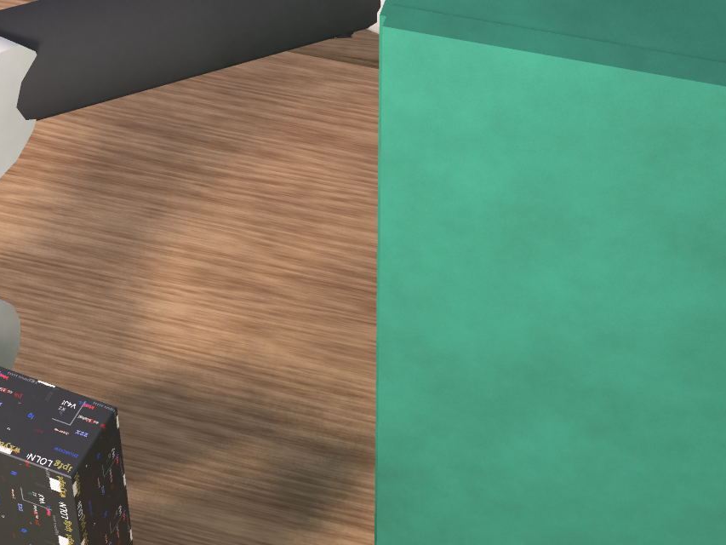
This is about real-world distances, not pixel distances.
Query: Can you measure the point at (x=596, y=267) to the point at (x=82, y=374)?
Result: Approximately 66.2 centimeters.
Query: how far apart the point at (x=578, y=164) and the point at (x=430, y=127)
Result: Around 7.7 centimeters, point to point.
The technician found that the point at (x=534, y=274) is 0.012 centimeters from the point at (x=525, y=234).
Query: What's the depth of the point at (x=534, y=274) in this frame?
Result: That's 128.9 centimeters.
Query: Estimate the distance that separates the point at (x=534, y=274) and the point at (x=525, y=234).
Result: 0.012 centimeters can't be right. It looks like about 3 centimeters.
